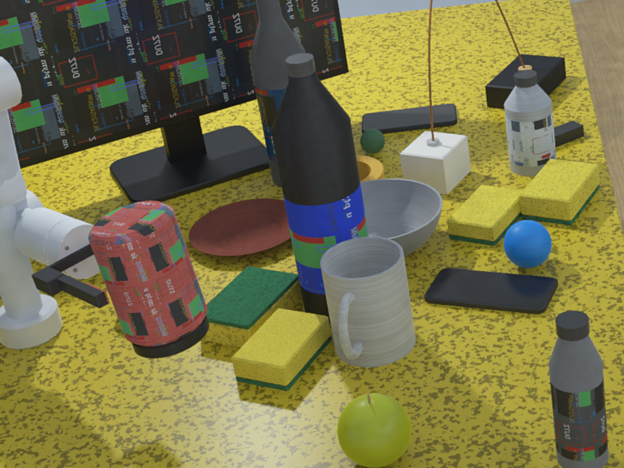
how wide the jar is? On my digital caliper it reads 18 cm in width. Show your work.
True size = 18.0 cm (from the question)
Answer: 18.0 cm
